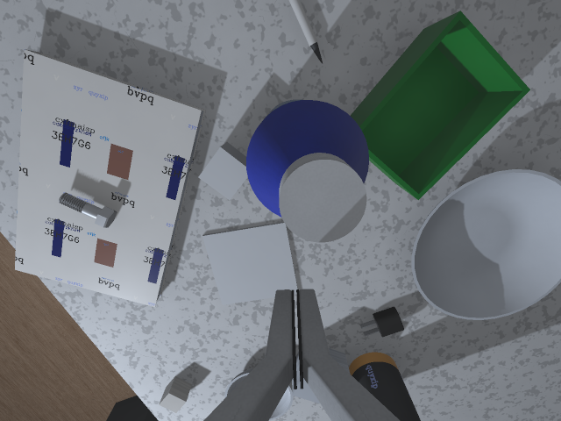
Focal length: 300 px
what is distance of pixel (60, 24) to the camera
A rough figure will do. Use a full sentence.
The range from the camera to pixel (60, 24) is 27 cm.
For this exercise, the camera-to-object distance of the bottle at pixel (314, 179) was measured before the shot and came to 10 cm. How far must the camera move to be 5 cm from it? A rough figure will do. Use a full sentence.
Going by the figure you gave, it's 5 cm.
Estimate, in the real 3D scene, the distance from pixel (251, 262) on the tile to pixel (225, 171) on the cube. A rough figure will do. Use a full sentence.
Going straight from pixel (251, 262) on the tile to pixel (225, 171) on the cube covers 12 cm.
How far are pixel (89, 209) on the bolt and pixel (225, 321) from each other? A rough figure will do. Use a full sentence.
From pixel (89, 209) on the bolt to pixel (225, 321) it is 20 cm.
